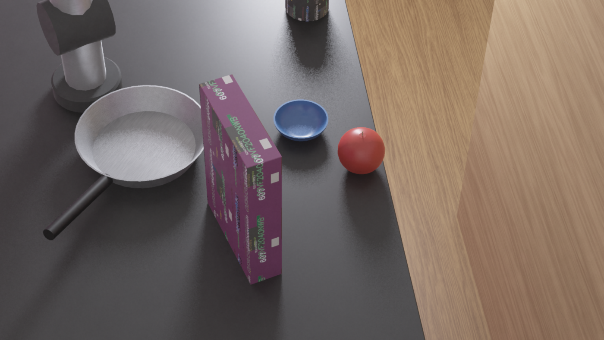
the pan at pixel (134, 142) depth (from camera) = 2.08 meters
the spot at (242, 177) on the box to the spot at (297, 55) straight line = 0.6 meters
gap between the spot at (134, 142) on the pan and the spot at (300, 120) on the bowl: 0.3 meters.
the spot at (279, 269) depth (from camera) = 1.83 meters
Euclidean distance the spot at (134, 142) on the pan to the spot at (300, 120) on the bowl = 0.3 meters
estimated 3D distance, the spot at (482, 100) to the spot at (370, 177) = 0.76 meters
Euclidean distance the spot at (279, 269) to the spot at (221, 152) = 0.23 meters
